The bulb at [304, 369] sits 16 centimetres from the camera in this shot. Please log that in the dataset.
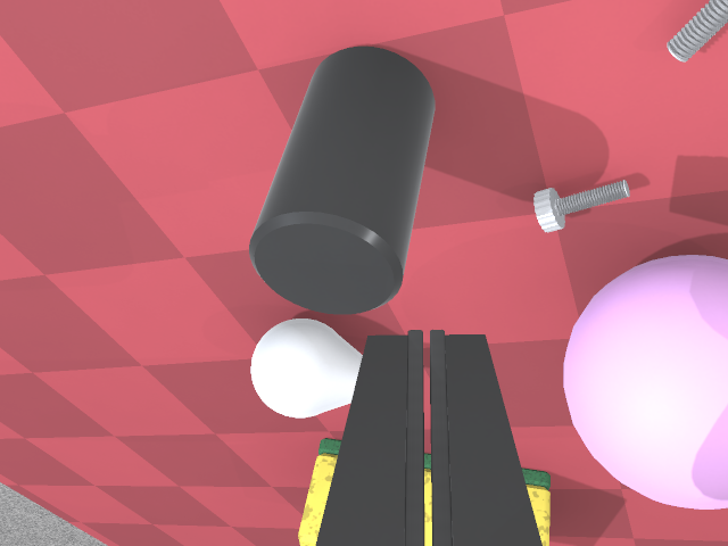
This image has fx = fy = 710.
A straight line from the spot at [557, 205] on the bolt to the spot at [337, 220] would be 5 centimetres long.
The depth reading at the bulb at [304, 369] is 16 centimetres.
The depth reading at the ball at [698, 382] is 11 centimetres.
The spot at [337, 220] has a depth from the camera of 9 centimetres.
